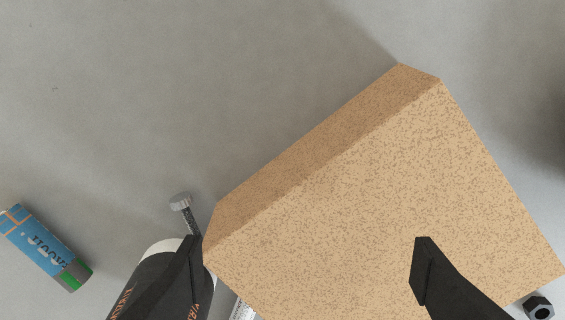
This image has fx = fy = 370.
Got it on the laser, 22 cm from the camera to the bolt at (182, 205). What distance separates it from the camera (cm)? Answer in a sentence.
Along the camera's viewing axis, the bolt at (182, 205) is 22 cm out.

